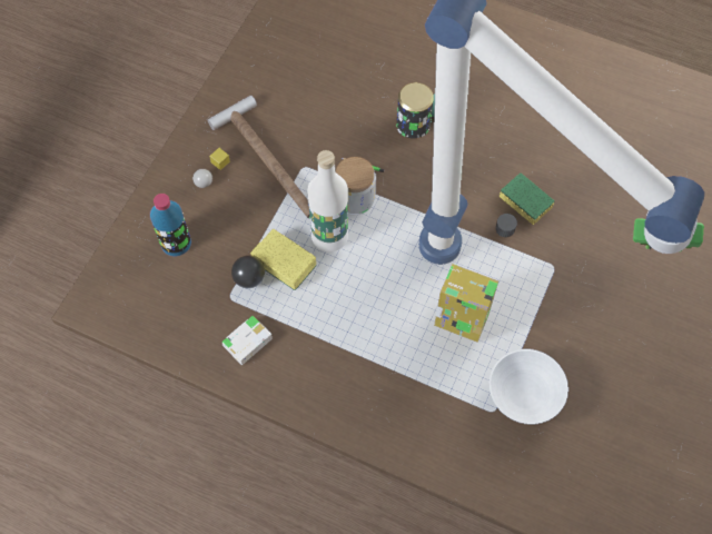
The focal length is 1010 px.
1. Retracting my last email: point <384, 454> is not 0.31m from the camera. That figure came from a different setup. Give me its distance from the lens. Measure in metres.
1.89m
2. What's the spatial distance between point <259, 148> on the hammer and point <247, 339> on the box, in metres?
0.44m
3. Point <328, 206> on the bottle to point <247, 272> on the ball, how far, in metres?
0.22m
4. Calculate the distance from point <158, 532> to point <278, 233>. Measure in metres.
1.03m
